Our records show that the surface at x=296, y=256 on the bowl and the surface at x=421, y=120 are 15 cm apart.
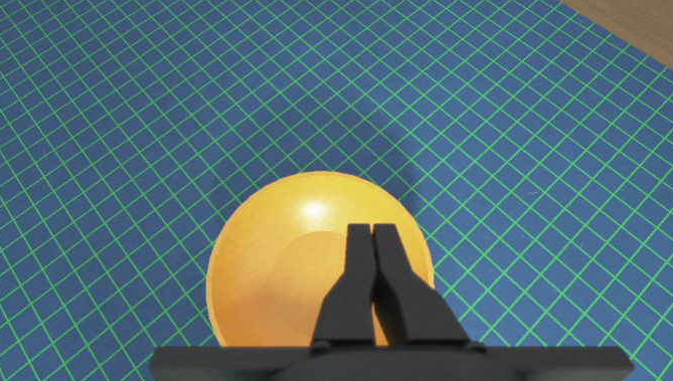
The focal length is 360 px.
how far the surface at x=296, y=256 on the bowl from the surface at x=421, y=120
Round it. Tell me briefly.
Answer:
From the surface at x=296, y=256 on the bowl to the surface at x=421, y=120 it is 15 cm.
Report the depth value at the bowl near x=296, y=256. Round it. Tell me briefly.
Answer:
Along the camera's viewing axis, the bowl near x=296, y=256 is 25 cm out.
